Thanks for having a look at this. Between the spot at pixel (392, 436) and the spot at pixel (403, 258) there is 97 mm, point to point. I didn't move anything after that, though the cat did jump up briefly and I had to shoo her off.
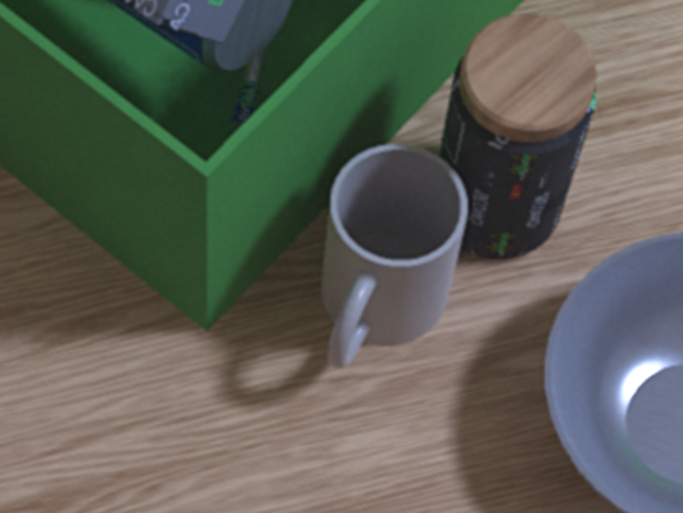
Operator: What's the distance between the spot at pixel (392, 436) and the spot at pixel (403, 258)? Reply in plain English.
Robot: 97 mm
